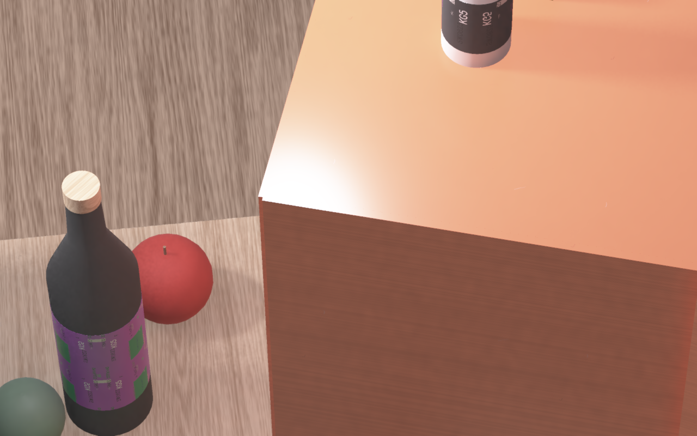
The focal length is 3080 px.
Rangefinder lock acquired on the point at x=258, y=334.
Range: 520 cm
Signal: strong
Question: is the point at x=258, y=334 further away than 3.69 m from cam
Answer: Yes

